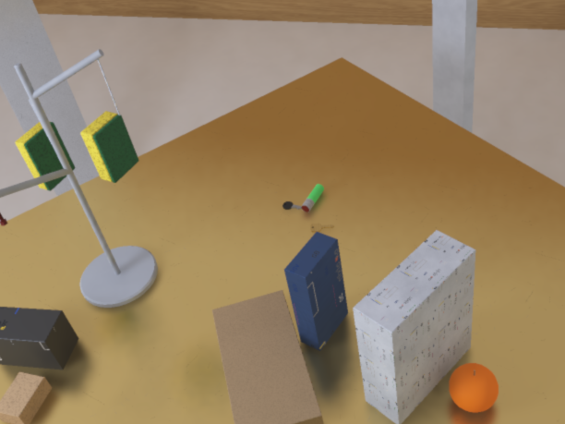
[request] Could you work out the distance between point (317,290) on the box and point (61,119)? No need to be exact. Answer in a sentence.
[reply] My estimate is 57 inches.
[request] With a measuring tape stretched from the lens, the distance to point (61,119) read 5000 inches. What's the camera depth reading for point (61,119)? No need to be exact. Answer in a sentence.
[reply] I think there's been a mix-up: it looks like 84 inches, not 5000 inches.
